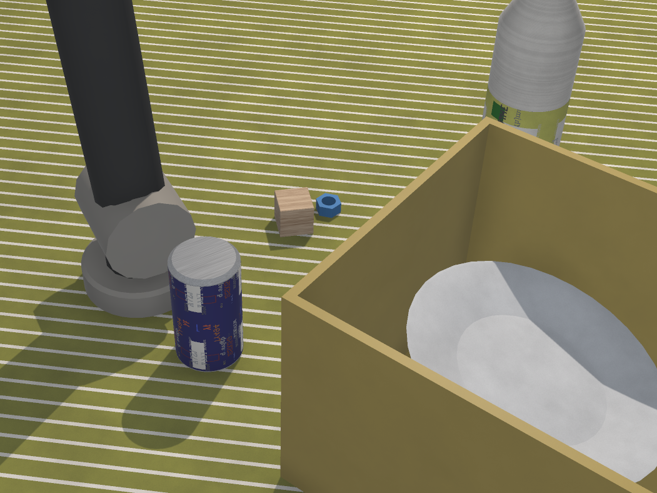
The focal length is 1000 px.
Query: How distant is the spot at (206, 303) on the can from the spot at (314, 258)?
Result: It's about 21.8 cm.
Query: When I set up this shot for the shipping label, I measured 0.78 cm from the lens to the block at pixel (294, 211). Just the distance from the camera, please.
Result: It looks closer to 109.4 cm, so I'd double-check that 0.78 cm.
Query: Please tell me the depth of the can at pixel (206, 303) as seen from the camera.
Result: The depth is 89.7 cm.
